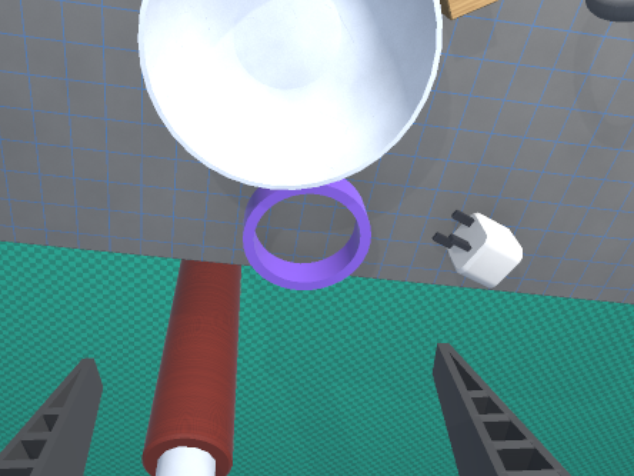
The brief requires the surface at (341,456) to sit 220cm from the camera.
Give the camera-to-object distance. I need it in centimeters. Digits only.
179.2
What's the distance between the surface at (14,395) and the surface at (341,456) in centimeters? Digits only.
101.1
